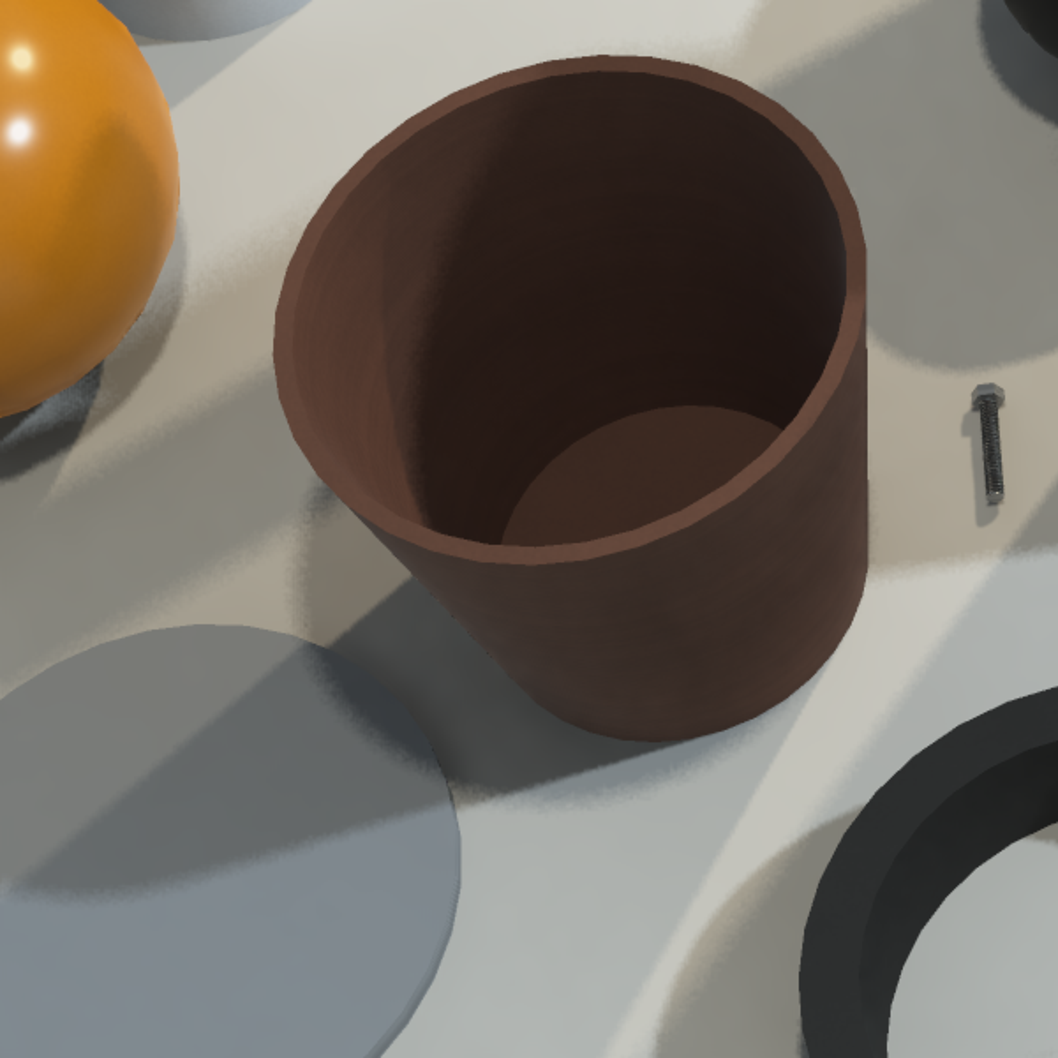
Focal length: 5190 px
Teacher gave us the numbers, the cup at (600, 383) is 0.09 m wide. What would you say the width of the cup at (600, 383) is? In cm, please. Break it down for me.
True size = 9.0 cm (your figure)
No estimate is needed, so the answer is 9.0 cm.
